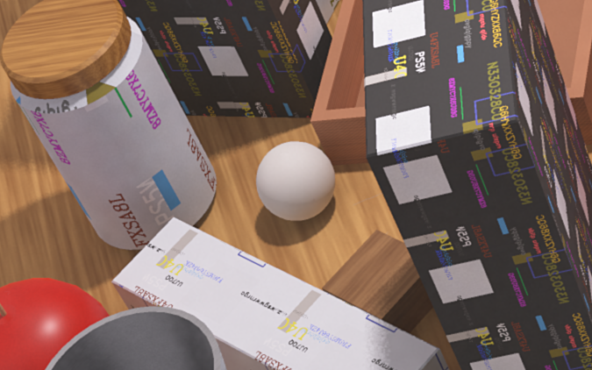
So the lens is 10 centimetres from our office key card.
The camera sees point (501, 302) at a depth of 79.1 centimetres.
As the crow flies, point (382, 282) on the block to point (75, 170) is 16.9 centimetres.
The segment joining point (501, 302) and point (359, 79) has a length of 29.8 centimetres.
